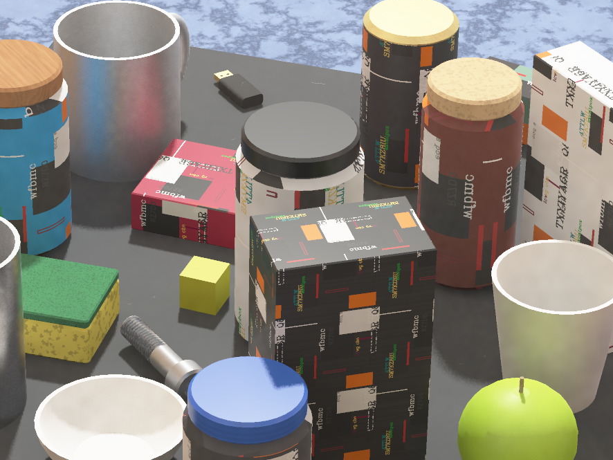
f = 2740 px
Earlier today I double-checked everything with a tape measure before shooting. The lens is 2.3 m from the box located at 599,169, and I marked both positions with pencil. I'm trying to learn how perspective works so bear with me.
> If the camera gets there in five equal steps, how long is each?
0.46 m
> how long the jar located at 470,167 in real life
Roughly 0.21 m
